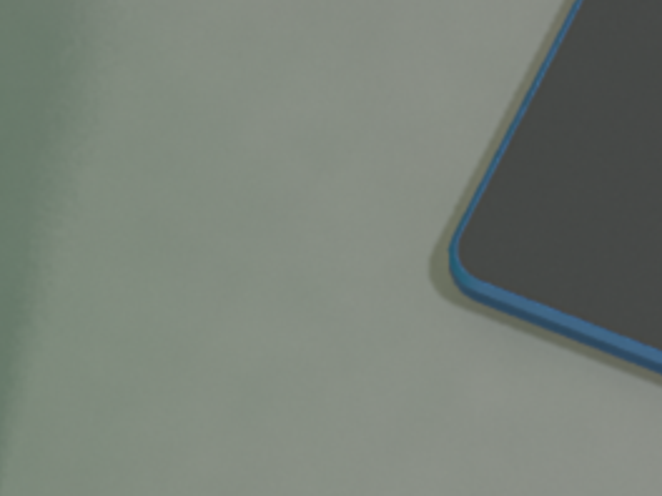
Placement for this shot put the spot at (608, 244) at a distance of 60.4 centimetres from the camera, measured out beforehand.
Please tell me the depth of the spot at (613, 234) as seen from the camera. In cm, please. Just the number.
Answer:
60.5
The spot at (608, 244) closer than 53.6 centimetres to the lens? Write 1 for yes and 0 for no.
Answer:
0
